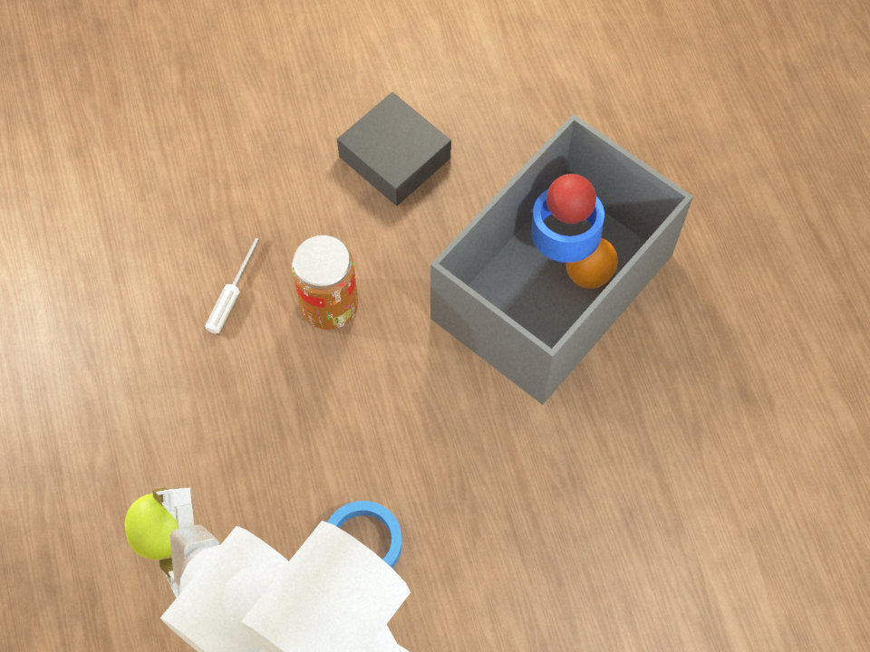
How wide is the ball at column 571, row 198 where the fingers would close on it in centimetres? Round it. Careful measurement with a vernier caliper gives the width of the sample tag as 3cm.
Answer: 6
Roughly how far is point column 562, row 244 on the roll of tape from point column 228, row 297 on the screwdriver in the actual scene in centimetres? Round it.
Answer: 47
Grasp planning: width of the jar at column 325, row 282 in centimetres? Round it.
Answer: 8
